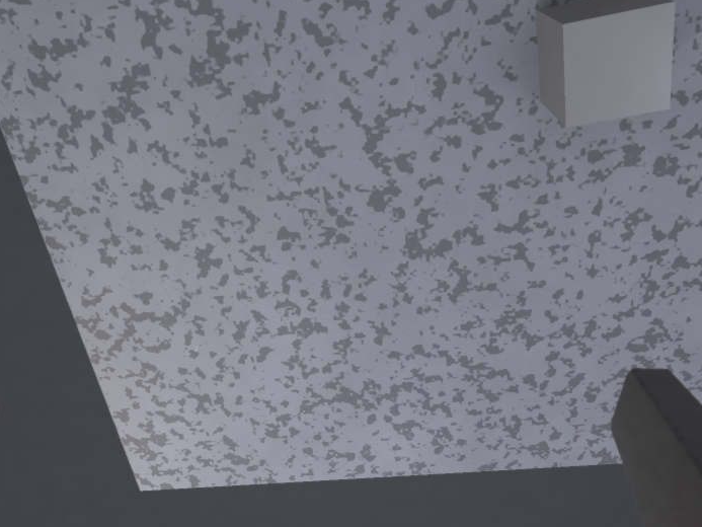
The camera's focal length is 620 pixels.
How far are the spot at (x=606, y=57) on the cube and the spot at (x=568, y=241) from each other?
~10.6 centimetres
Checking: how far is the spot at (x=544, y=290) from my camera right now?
32.5 centimetres, roughly.
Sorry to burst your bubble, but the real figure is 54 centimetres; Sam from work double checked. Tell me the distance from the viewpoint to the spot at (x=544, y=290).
54 centimetres from the camera.
